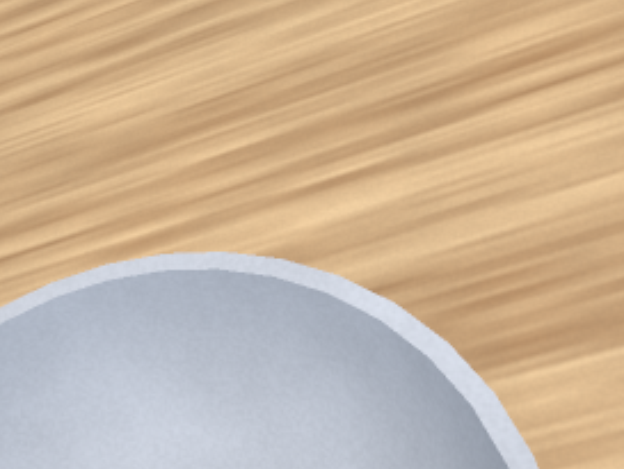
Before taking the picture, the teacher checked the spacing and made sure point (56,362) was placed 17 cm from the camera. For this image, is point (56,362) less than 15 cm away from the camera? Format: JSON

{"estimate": false}

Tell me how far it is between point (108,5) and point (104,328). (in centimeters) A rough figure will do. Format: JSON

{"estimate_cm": 13}

